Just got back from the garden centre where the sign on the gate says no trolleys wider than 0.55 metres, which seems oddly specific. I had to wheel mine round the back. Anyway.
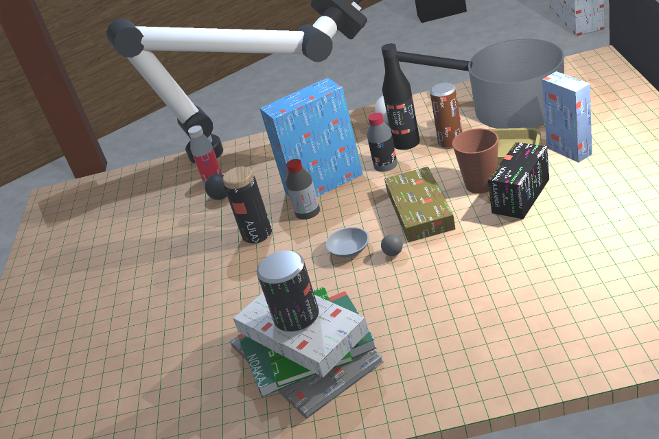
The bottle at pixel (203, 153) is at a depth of 1.76 metres.
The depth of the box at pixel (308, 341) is 1.23 metres.
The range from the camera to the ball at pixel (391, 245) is 1.45 metres.
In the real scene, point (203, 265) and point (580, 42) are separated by 2.7 metres, point to point.
